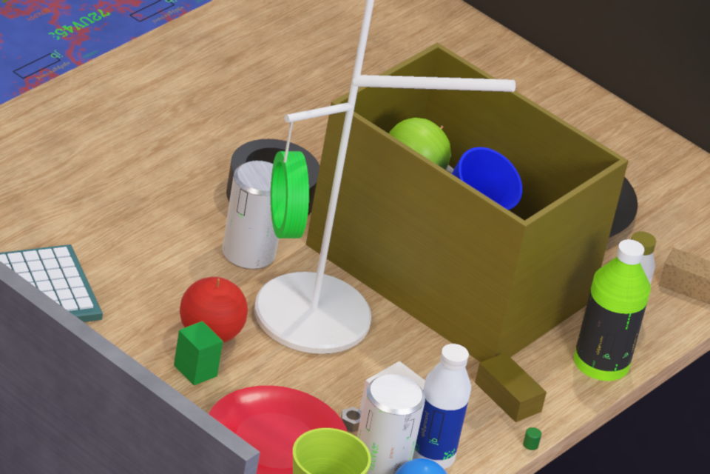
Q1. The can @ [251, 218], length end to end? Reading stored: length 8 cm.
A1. 8 cm

